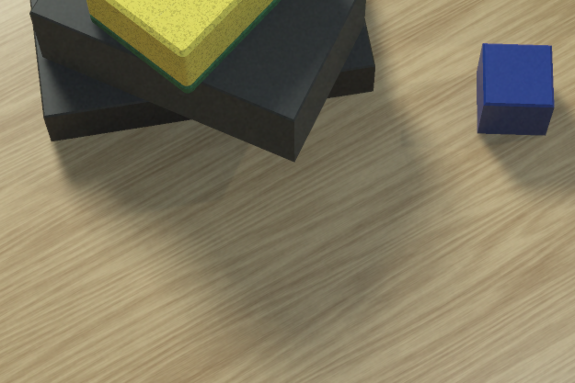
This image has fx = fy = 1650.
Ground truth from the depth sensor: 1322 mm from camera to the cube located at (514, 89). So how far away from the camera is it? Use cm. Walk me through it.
Distance: about 132.2 cm (as stated)
Answer: 132.2 cm
